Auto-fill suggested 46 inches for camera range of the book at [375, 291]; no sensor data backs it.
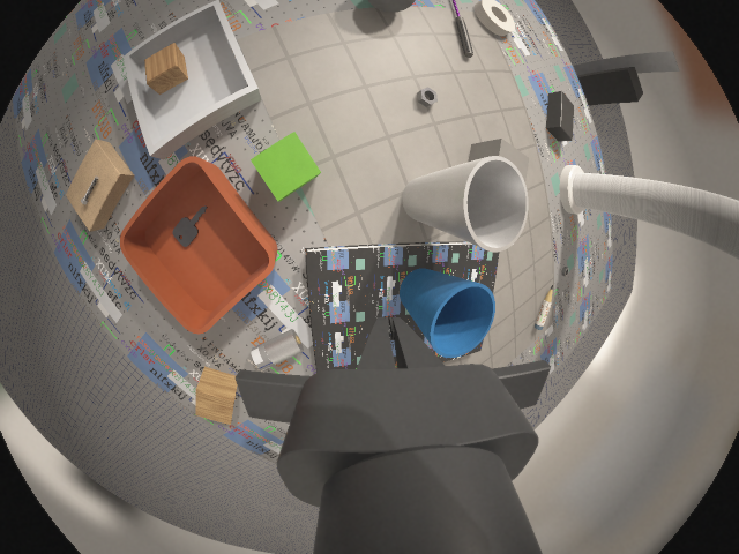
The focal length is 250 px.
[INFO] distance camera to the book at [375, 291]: 9.7 inches
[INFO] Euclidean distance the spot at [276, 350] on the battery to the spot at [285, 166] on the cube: 6.6 inches
